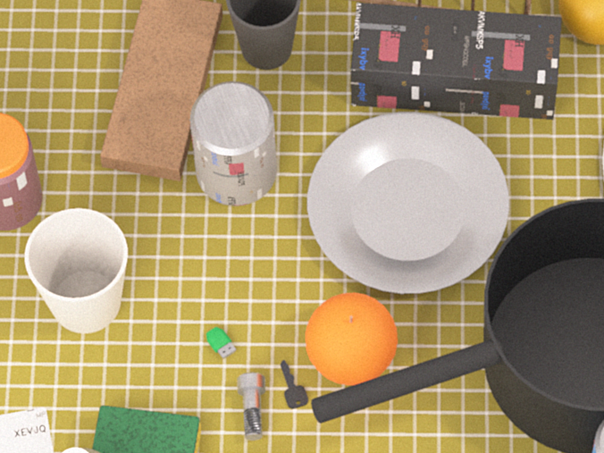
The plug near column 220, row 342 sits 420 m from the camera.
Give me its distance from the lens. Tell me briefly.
Roughly 2.7 m. The 420 m figure must have the wrong number or unit.

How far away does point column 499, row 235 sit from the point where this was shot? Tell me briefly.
Around 2.73 m.

